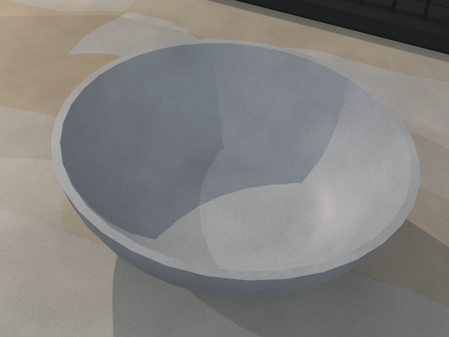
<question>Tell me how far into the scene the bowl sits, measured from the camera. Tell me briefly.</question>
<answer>Relative to the camera, the bowl sits at a depth of 24.4 centimeters.</answer>
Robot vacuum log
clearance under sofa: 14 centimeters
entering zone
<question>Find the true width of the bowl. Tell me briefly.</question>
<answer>The width of the bowl is 12.1 centimeters.</answer>
